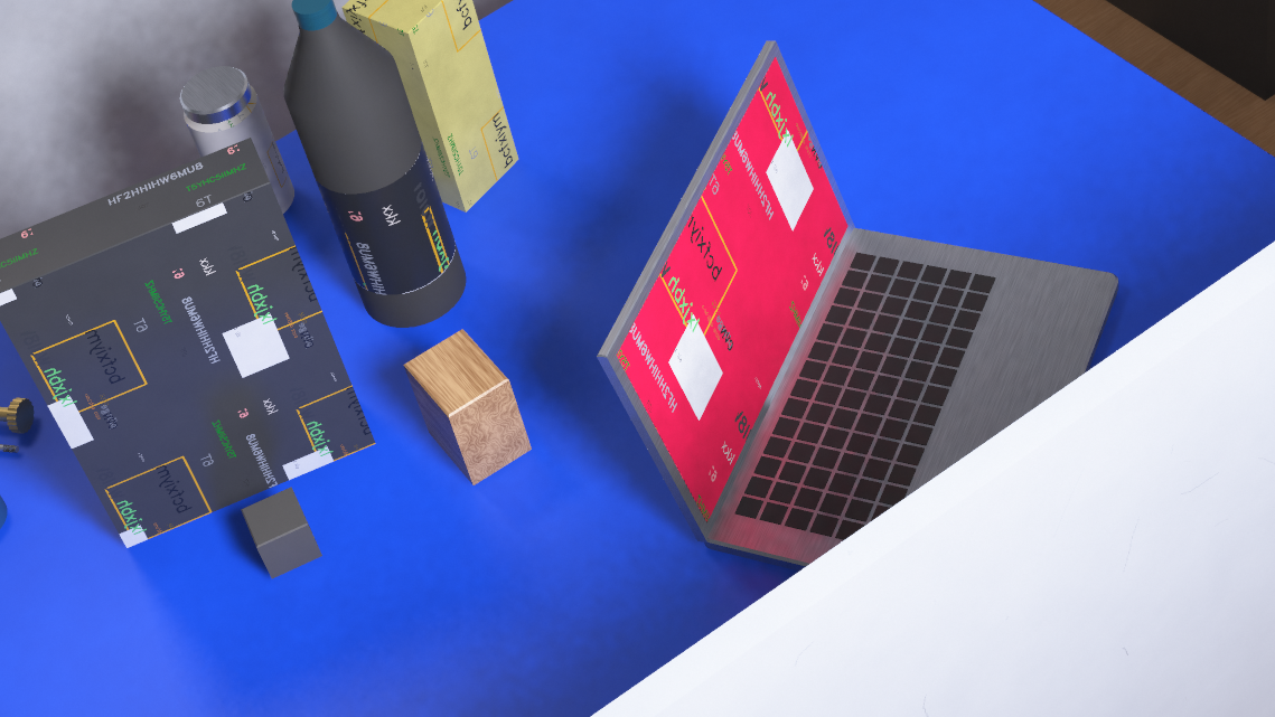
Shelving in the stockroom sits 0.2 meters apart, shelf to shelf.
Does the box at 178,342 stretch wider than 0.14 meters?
Yes
